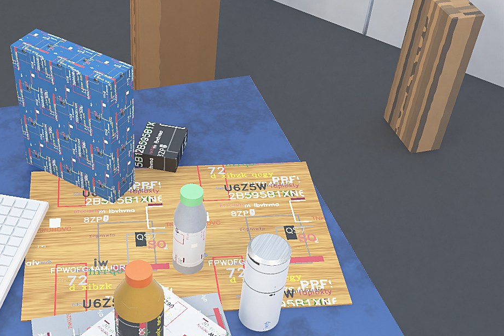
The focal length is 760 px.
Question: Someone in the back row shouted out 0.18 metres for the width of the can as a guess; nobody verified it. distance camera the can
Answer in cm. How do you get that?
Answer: Physical size ≈ 5.1 cm
Opposite edges: (243, 278), (284, 286)
Size in the image = √((284 − 243)² + (286 − 278)²) = 42 px
Depth = focal length × physical size / size in the image = 760 × 5.1 / 42 = 92.3 cm
